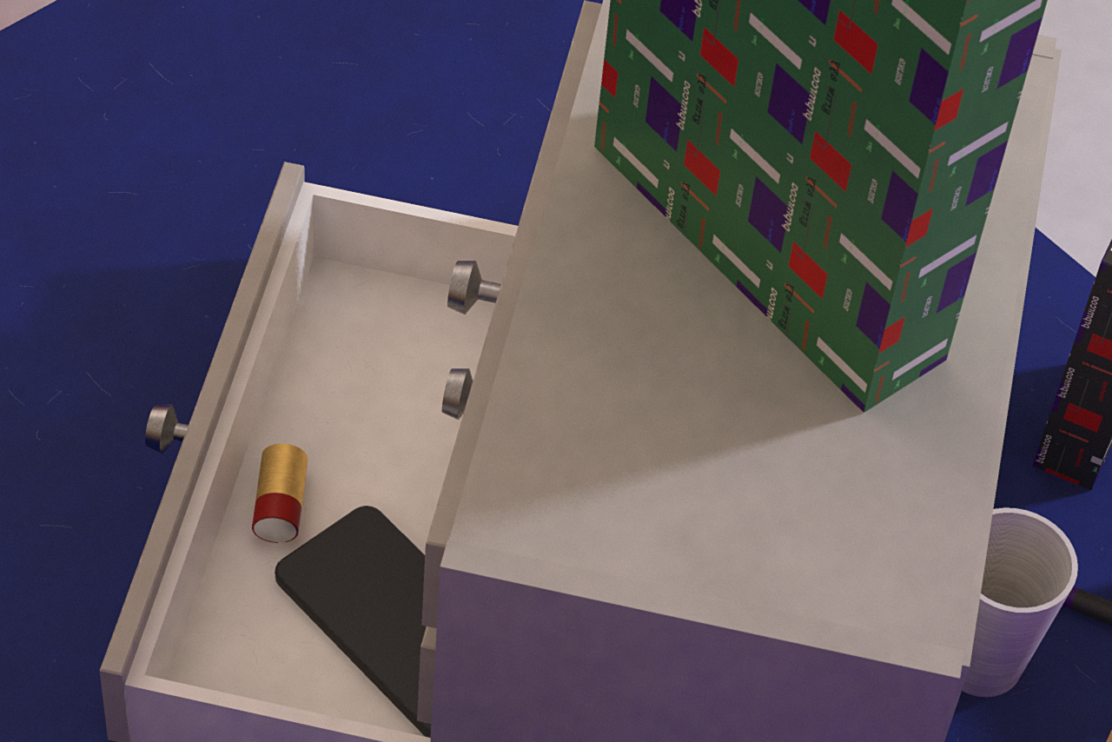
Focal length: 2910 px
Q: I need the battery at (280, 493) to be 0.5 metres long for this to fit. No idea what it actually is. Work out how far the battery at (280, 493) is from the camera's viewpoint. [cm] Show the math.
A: Physical span ≈ 5.5 cm
Endpoints: (273, 541), (286, 444)
Apparent span = √((286 - 273)² + (541 - 444)²) = 98 px
Distance from the camera = focal length × physical span / apparent span = 2910 × 5.5 / 98 = 163.3 cm
